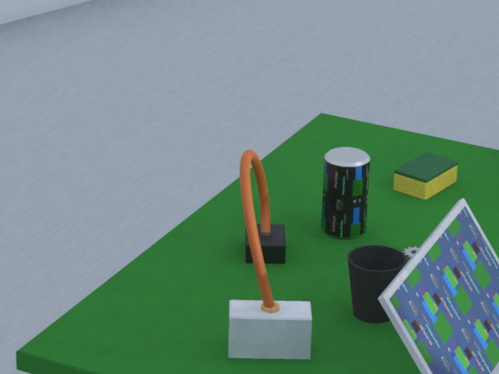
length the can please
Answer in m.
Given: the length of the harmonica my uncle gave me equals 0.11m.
0.13m
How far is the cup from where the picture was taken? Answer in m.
2.61m
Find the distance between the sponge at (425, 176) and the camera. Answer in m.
3m
